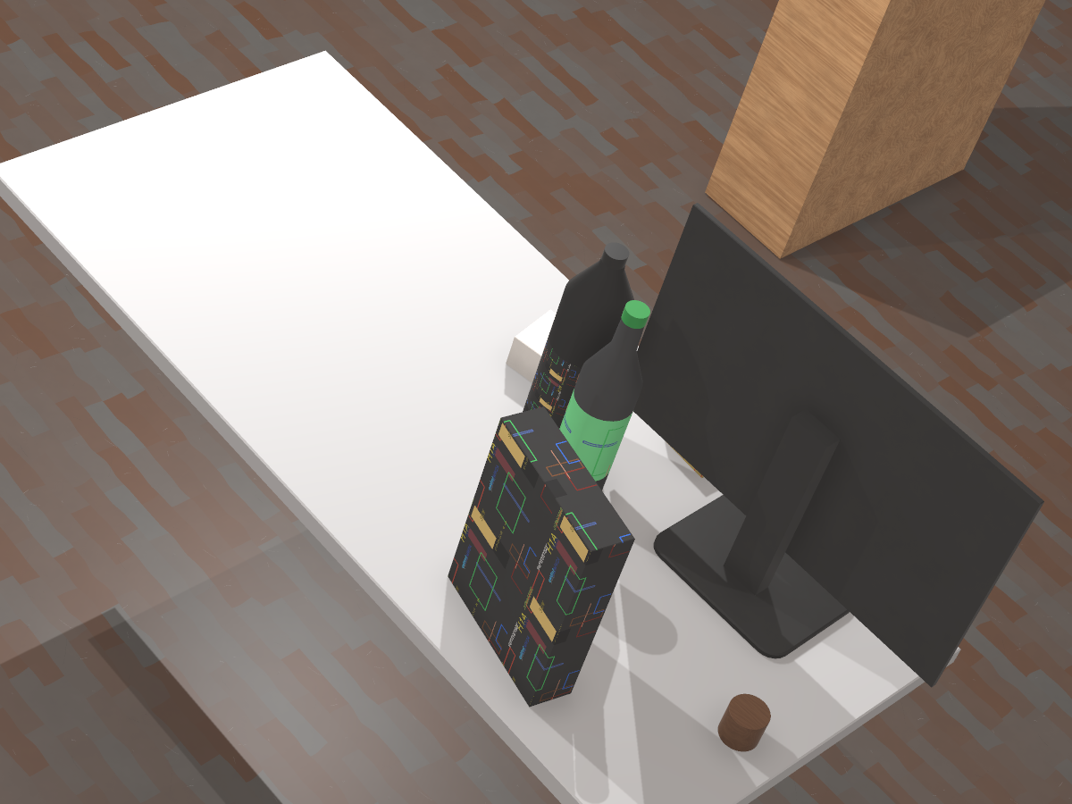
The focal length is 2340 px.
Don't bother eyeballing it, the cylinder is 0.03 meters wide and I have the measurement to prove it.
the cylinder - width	0.03 meters
